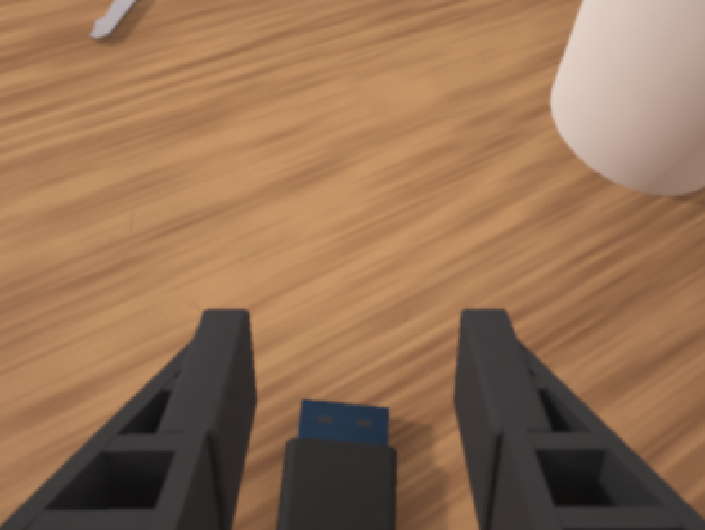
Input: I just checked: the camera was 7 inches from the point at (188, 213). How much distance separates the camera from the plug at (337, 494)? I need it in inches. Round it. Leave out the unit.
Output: 6
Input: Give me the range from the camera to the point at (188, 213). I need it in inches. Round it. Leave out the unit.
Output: 7
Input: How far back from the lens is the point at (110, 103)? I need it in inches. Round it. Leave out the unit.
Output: 8
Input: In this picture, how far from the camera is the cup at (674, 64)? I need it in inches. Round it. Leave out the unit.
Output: 6
